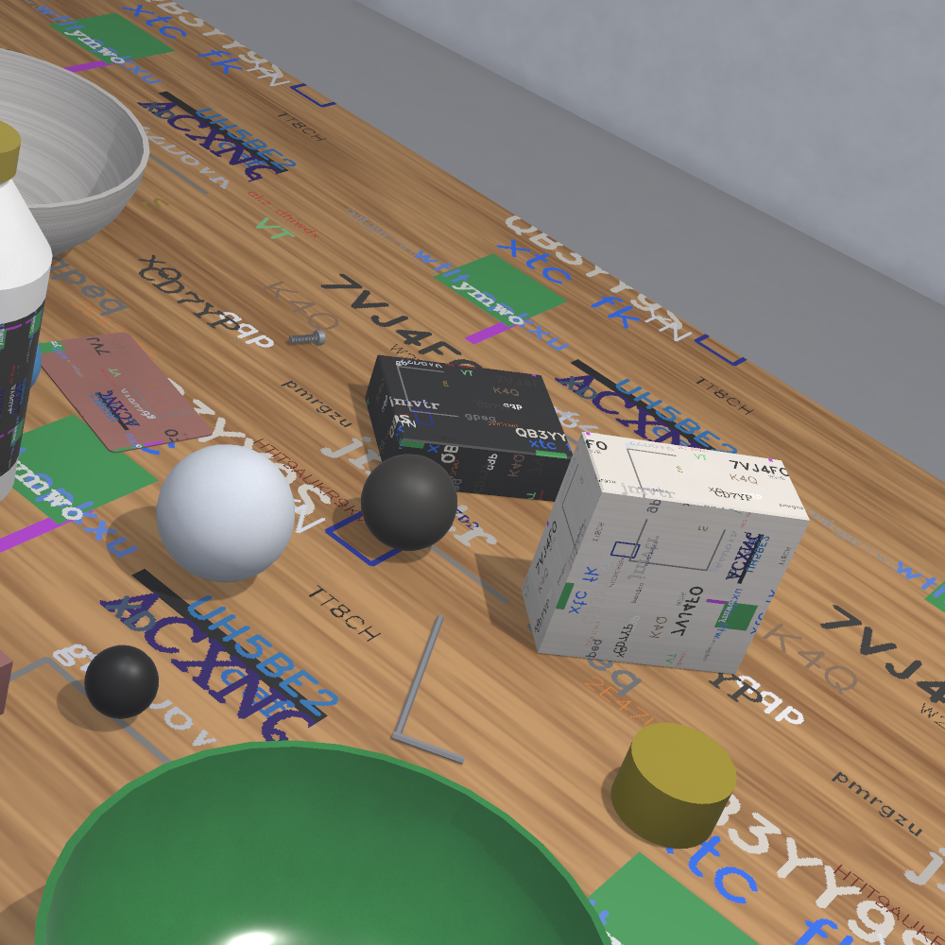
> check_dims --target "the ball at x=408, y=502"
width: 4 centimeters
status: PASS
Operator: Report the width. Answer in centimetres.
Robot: 4
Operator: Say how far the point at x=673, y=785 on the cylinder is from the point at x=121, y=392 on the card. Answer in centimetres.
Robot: 31.1
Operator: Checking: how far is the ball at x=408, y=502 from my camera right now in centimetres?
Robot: 75.3
